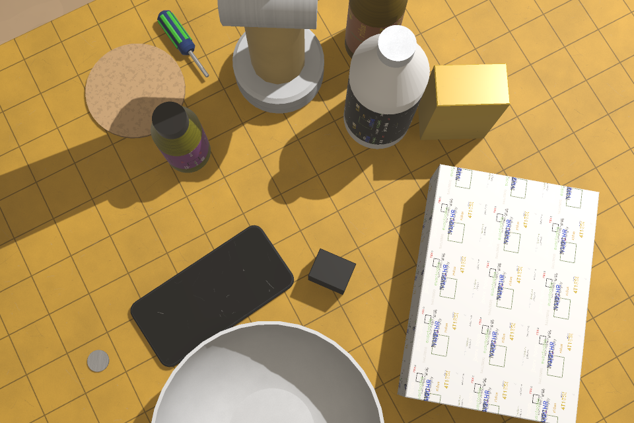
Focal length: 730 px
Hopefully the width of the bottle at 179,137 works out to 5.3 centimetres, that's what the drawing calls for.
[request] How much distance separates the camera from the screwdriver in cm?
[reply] ~72.9 centimetres.
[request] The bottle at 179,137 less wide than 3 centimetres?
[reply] No.
